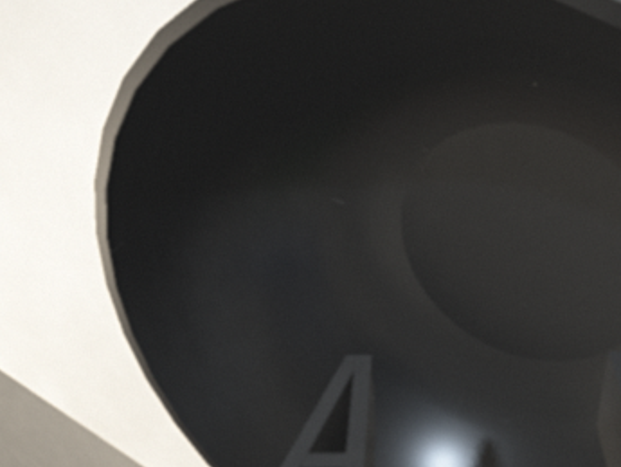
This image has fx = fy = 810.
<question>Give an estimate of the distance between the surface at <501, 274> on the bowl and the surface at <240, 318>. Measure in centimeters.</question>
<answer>around 6.9 cm</answer>
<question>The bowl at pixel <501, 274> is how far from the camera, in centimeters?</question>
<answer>around 20 cm</answer>
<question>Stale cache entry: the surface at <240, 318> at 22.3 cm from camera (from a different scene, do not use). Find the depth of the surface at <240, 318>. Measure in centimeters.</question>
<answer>around 21.6 cm</answer>
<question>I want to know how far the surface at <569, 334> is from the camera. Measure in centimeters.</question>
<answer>around 19.8 cm</answer>
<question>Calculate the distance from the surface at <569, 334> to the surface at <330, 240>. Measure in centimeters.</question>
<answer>around 6.6 cm</answer>
